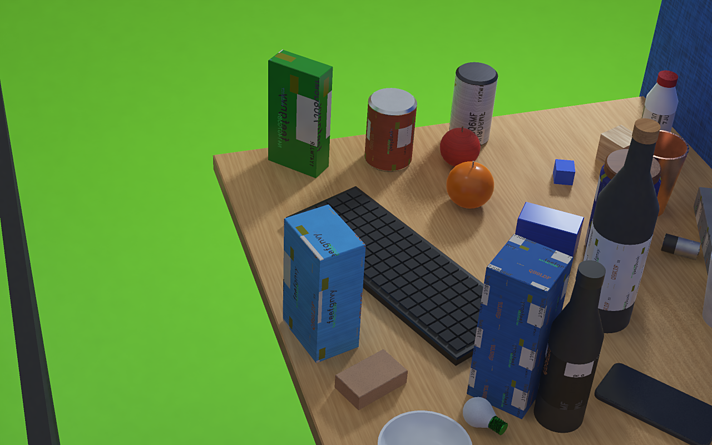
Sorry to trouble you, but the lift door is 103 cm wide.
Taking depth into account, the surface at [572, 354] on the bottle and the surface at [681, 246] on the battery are 42 cm apart.
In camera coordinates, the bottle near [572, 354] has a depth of 129 cm.
